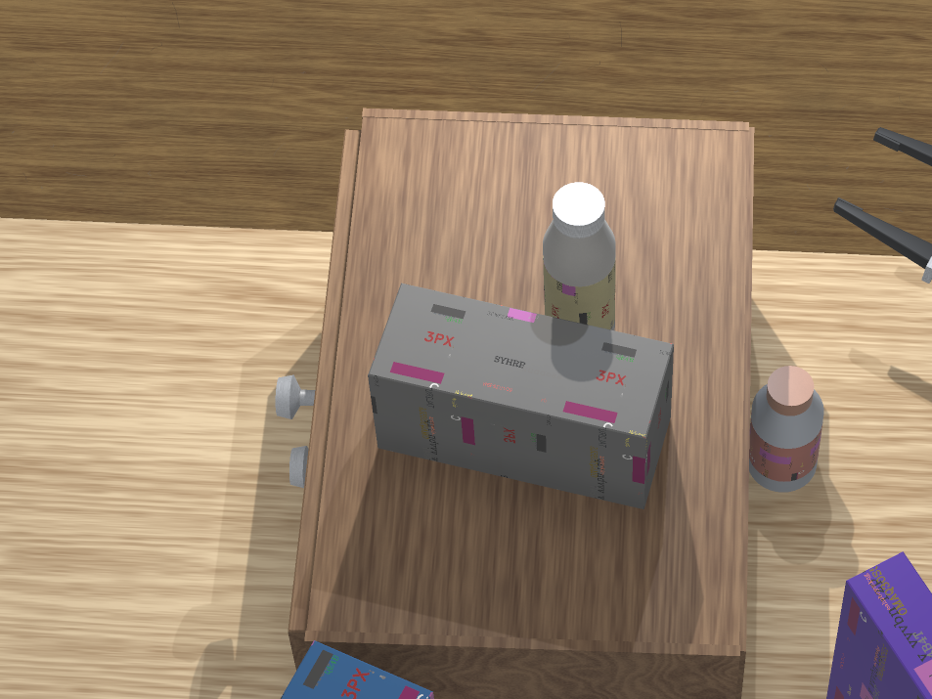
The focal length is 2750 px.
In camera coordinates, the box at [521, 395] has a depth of 1.55 m.
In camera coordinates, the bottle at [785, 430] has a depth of 1.77 m.
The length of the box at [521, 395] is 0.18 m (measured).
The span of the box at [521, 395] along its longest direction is 0.18 m.
